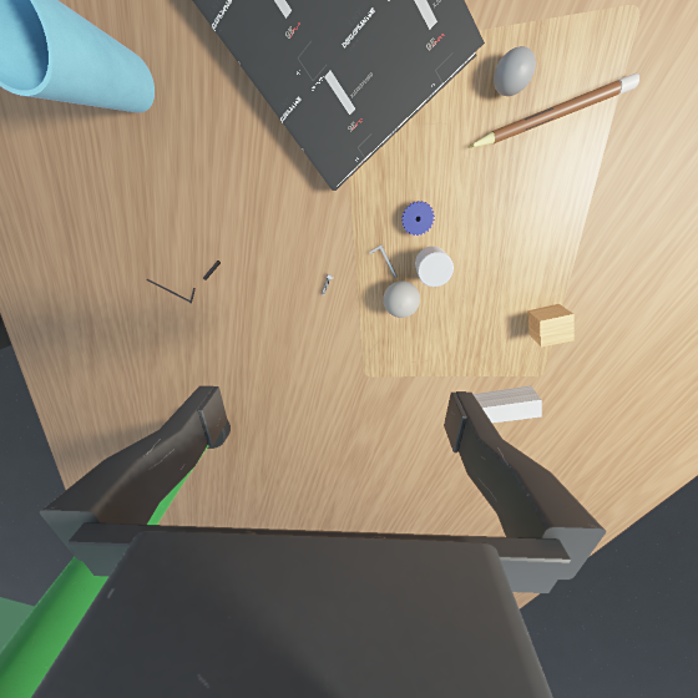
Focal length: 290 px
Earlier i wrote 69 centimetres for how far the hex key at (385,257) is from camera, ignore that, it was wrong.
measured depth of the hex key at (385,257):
34.3 centimetres
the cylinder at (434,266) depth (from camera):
30.6 centimetres
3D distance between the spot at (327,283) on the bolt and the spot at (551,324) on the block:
26.1 centimetres
